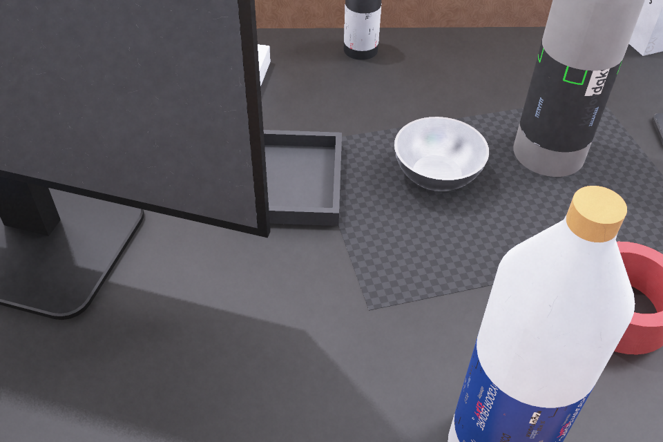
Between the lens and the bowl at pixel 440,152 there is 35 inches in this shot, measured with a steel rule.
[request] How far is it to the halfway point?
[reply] 17.5 inches
